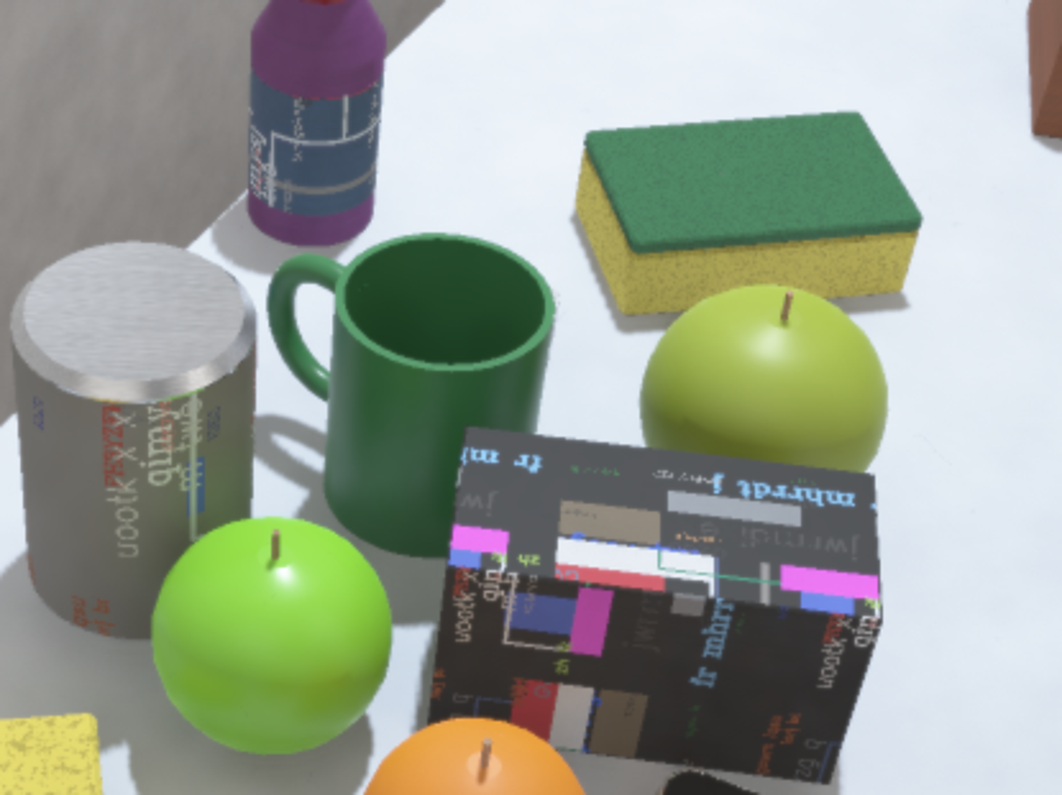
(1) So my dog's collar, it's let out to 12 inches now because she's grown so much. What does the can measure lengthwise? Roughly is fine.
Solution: Roughly 5 inches.
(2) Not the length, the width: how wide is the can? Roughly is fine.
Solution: I'd estimate 3 inches.
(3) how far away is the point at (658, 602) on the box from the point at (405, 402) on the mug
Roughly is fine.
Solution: 4 inches
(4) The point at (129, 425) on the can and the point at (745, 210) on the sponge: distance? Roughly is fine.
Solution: Close to 12 inches.
